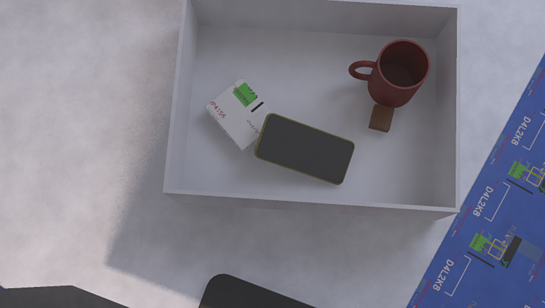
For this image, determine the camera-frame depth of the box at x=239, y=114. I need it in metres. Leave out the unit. 0.926
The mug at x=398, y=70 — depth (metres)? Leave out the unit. 0.963
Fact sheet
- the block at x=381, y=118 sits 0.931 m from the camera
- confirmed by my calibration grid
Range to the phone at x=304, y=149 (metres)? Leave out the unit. 0.905
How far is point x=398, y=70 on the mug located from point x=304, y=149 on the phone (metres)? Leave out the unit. 0.207
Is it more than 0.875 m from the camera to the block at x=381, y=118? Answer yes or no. yes
